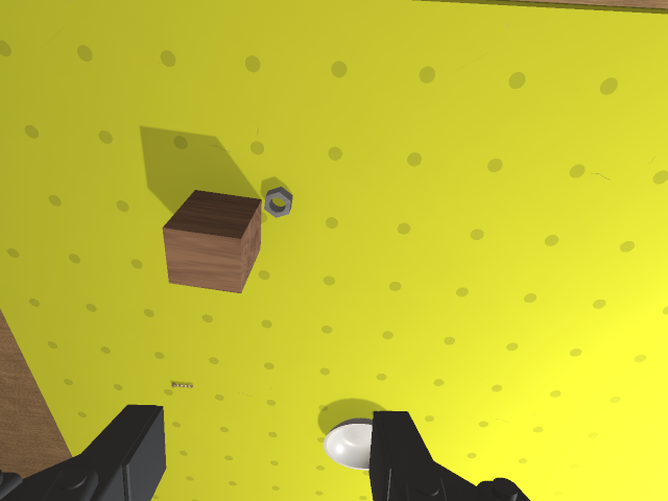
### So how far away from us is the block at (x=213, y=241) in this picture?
Measured from the camera, the block at (x=213, y=241) is 11.2 in away.

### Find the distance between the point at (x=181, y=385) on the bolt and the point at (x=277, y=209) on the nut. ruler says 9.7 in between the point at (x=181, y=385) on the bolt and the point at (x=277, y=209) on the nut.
Between the point at (x=181, y=385) on the bolt and the point at (x=277, y=209) on the nut, the distance is 9.7 in.

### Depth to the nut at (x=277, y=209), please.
Measured from the camera, the nut at (x=277, y=209) is 13 in away.

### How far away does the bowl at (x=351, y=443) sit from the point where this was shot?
Seen from the camera, the bowl at (x=351, y=443) lies at a depth of 19 in.

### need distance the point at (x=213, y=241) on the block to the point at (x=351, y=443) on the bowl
The segment joining the point at (x=213, y=241) on the block and the point at (x=351, y=443) on the bowl has a length of 12.3 in.

